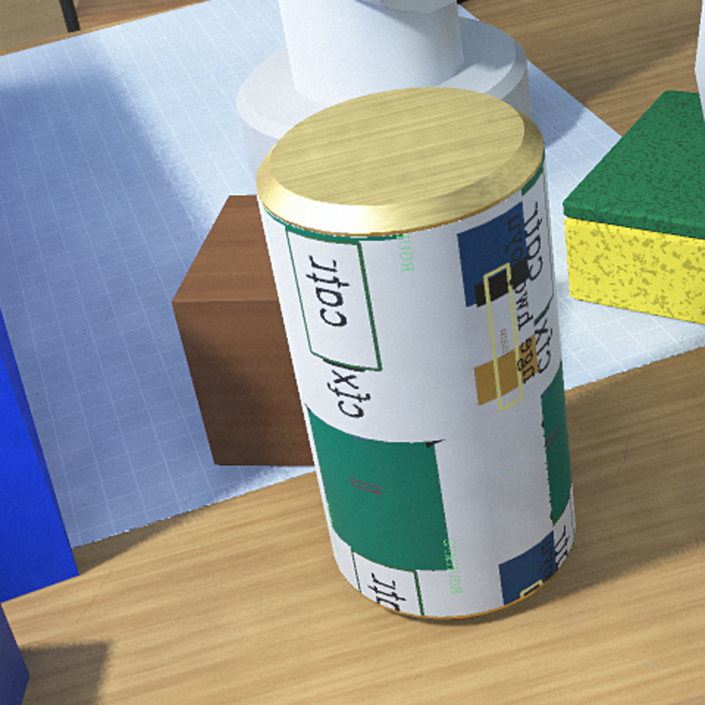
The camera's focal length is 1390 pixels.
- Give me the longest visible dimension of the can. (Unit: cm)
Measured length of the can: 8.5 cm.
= 8.5
